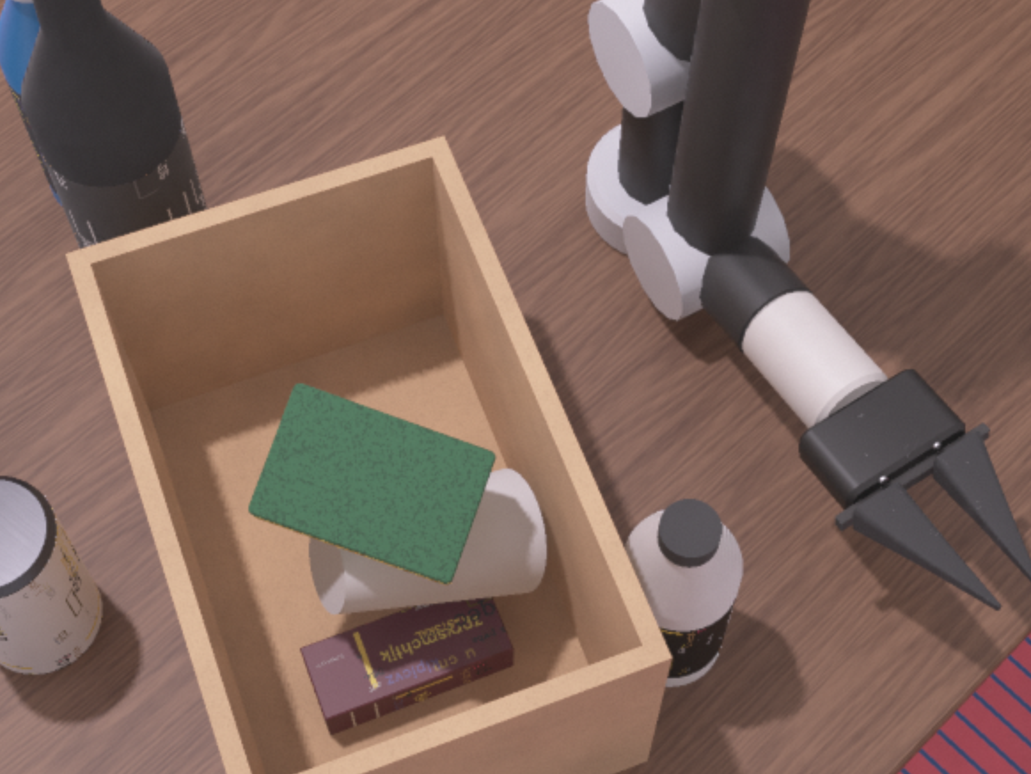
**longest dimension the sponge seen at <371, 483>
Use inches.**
About 4.1 inches

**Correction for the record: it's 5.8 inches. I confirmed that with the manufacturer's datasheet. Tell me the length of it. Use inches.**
5.8 inches

